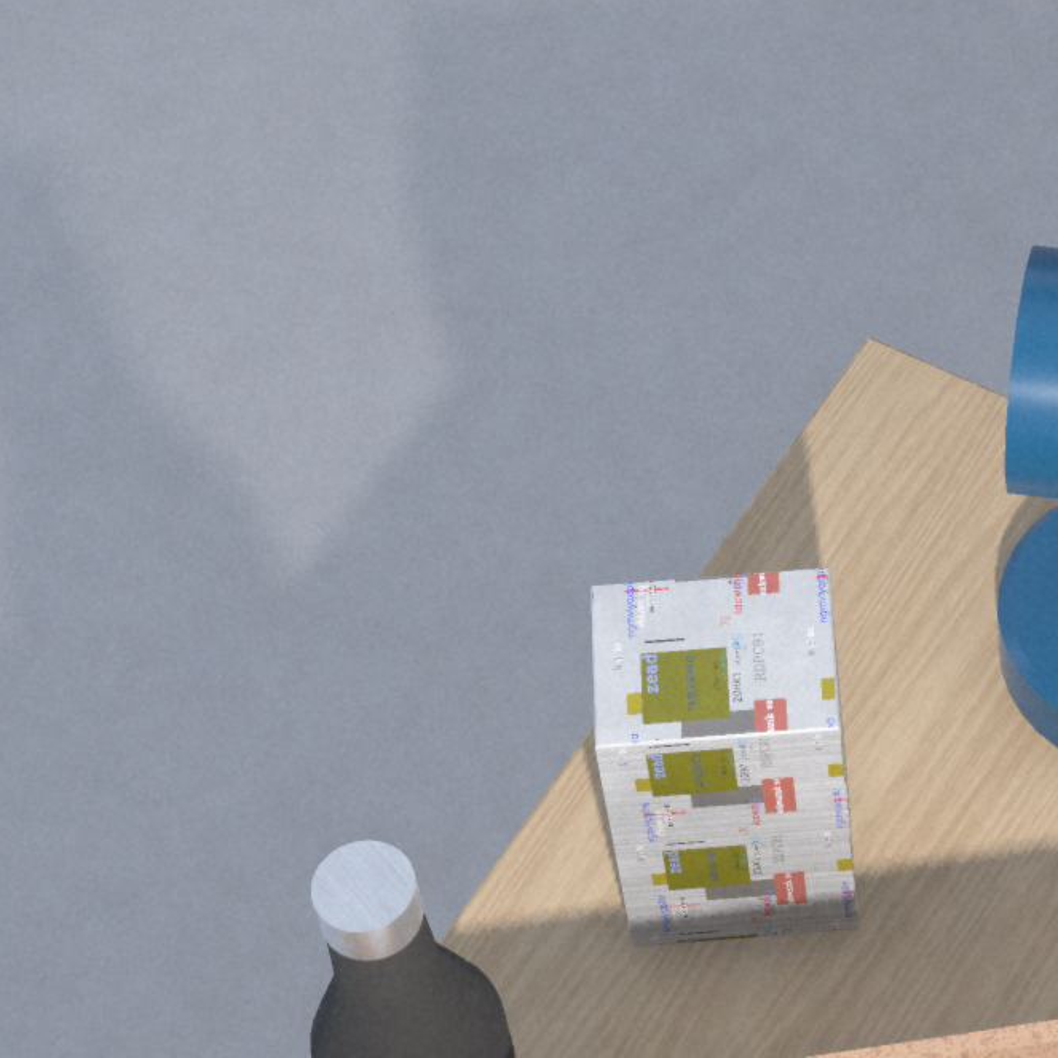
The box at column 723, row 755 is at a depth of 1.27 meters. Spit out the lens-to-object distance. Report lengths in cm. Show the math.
Depth = 127.0 cm (given)
Answer: 127.0 cm
